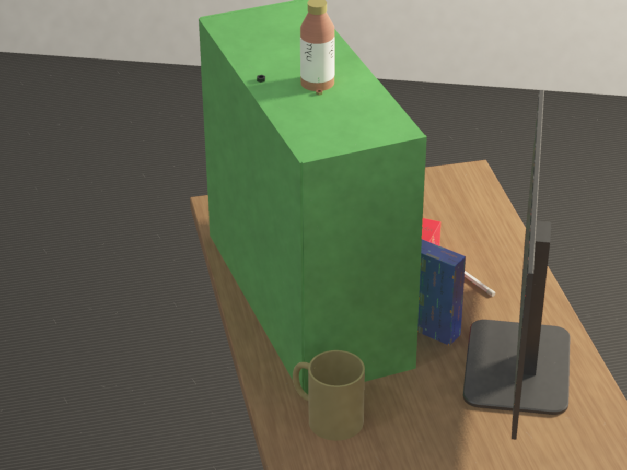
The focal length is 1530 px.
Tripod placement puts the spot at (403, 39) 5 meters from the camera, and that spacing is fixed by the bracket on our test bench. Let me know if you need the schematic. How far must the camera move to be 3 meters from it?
That comes to 2 meters.
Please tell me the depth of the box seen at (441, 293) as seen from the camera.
That's 2.53 meters.
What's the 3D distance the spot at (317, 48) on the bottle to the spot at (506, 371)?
Straight line: 0.62 meters.
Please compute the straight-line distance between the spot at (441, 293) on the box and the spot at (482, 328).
It comes to 0.12 meters.
